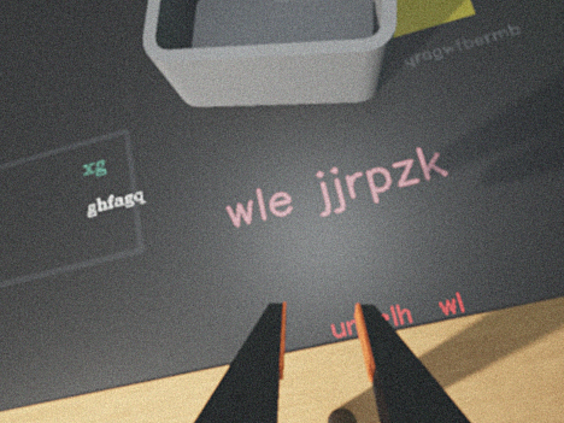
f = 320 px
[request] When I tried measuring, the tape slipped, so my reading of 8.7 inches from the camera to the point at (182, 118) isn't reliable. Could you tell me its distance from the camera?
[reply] 8.4 inches
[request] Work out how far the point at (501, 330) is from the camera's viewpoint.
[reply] 36.5 inches
